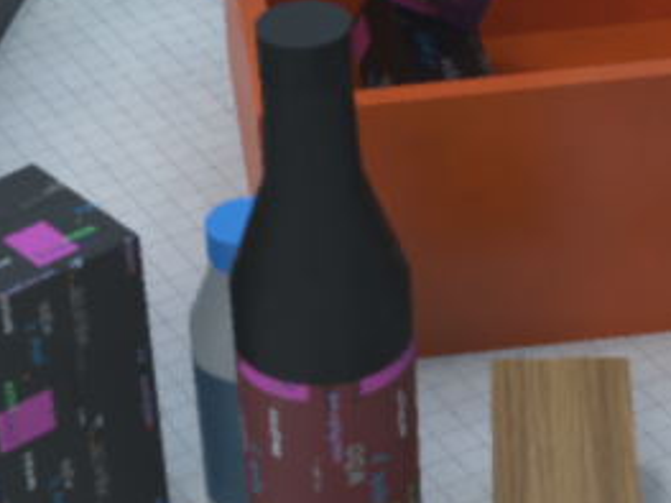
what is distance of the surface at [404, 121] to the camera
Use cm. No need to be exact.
97 centimetres

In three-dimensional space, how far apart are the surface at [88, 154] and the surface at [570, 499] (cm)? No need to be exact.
38 centimetres

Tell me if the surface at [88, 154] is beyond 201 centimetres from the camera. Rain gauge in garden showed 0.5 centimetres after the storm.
no

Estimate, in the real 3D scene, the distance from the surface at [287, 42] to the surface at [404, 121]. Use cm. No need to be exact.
20 centimetres

